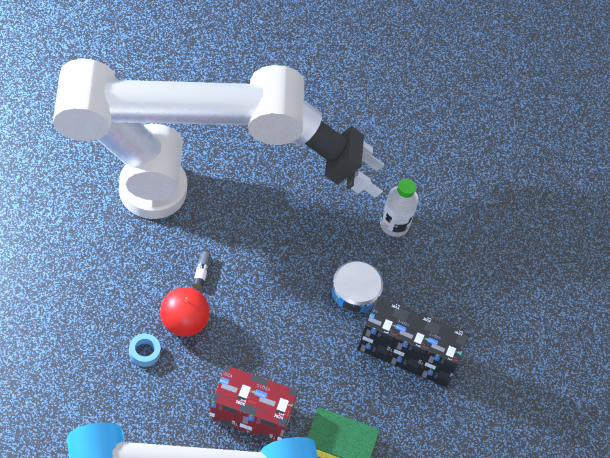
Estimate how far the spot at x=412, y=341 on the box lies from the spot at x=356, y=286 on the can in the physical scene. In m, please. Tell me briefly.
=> About 0.16 m, straight-line.
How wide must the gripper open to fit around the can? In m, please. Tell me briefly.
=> It's about 0.08 m across.
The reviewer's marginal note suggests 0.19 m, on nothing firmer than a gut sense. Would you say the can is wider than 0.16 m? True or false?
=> False.
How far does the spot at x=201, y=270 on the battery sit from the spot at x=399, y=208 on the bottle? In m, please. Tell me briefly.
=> Just about 0.35 m.
